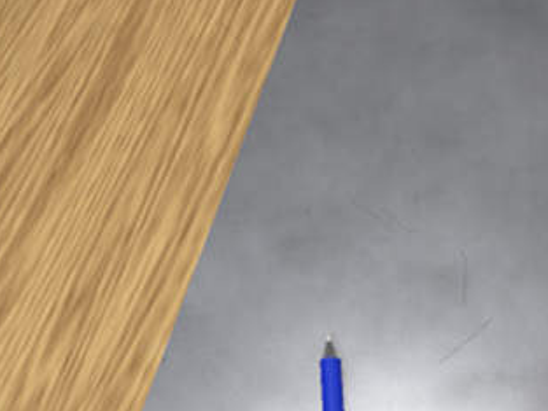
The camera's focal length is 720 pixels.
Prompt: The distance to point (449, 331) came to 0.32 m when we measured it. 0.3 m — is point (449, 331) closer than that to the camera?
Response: No.

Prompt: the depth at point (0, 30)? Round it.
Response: 0.48 m.

